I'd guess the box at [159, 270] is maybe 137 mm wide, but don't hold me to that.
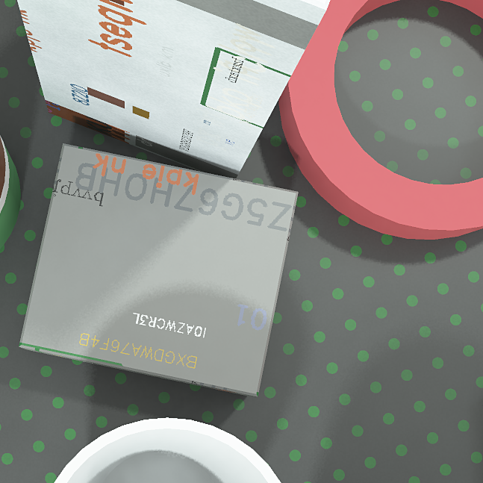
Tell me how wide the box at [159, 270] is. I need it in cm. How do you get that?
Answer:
Depth ≈ 36.2 cm
Edge pixels: (40, 245), (277, 294)
Apparent size = √((277 - 40)² + (294 - 245)²) = 242 px
Focal length ≈ 1060 px
Actual size = depth × apparent size / focal length = 36.2 × 242 / 1060 = 8.3 cm
